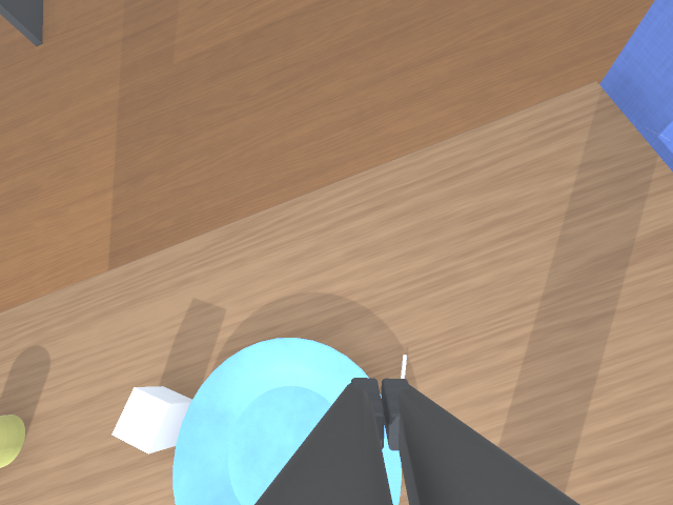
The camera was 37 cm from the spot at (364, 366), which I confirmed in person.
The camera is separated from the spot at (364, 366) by 37 cm.
